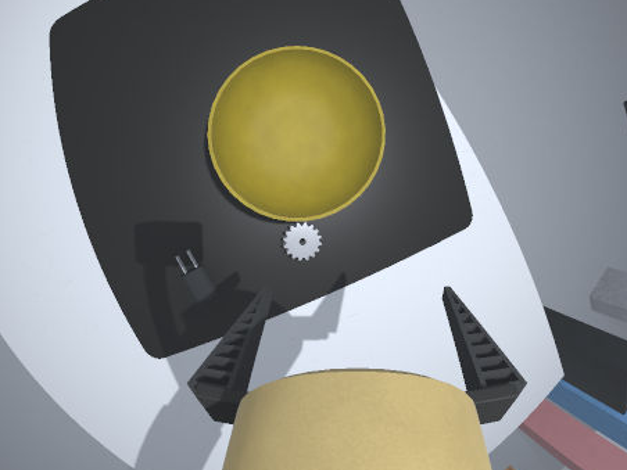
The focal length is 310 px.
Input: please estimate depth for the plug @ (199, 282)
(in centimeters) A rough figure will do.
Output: around 27cm
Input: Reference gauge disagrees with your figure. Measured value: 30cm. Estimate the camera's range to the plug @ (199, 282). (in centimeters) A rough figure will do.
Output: 30cm
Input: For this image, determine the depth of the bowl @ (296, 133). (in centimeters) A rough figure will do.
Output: around 31cm
